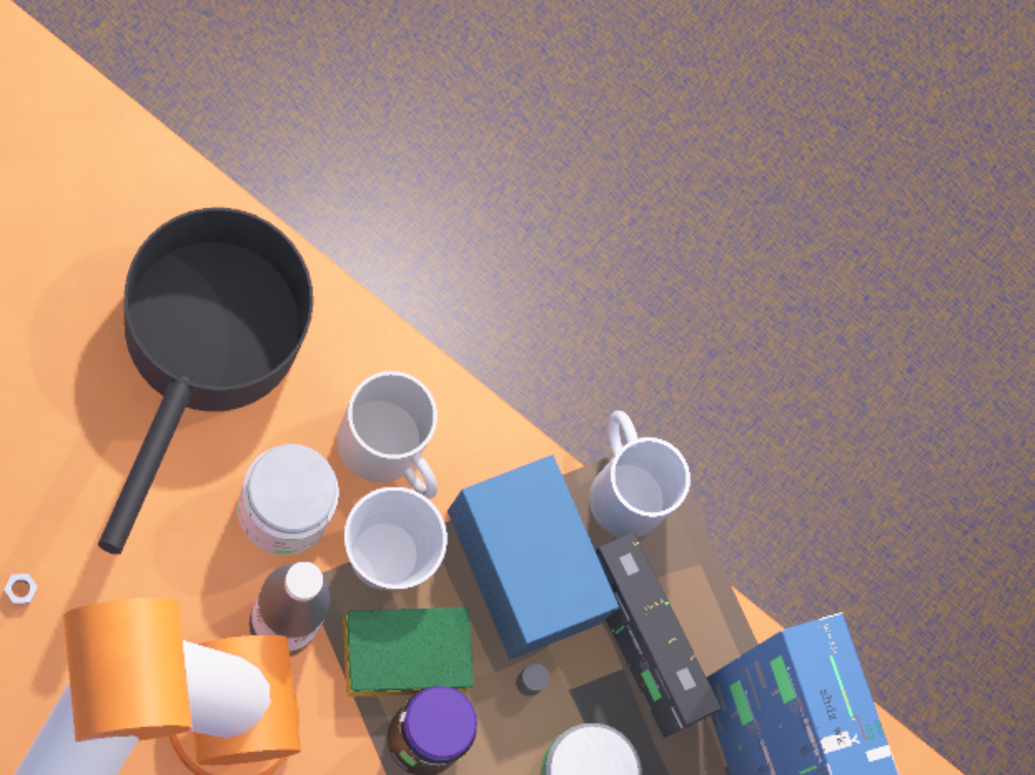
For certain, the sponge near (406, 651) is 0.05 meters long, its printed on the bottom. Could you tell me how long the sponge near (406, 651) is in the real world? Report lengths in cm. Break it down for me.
Actual size = 5.0 cm (given)
No estimate is needed, so the answer is 5.0 cm.
